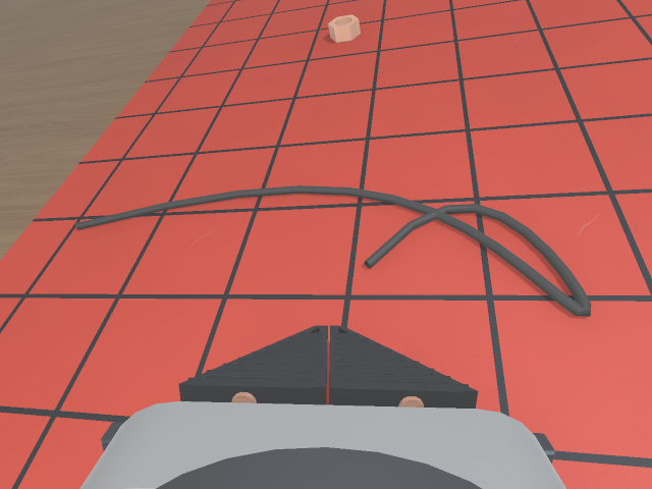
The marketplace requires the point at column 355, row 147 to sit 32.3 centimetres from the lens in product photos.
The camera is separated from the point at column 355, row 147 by 21.8 centimetres.
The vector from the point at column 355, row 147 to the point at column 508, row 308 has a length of 11.3 centimetres.
